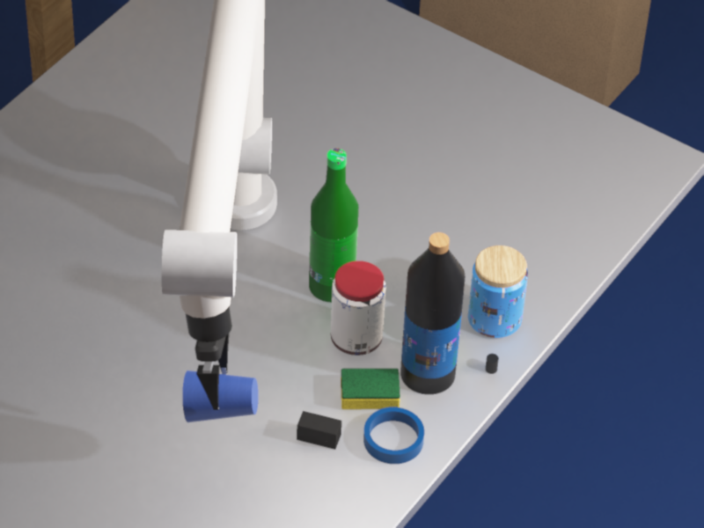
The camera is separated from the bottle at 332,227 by 3.71 metres.
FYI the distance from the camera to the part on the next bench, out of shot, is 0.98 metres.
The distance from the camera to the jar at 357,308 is 3.68 metres.
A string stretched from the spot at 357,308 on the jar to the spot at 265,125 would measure 0.37 metres.
